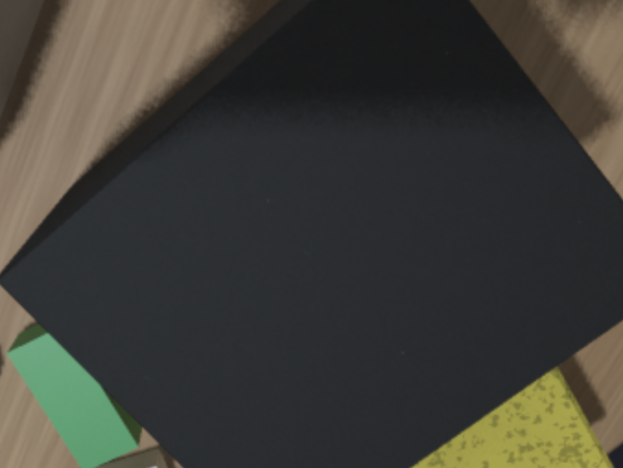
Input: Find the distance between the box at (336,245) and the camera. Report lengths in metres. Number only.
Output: 0.19
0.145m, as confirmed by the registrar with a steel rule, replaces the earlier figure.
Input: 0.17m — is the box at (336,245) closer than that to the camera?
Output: Yes.
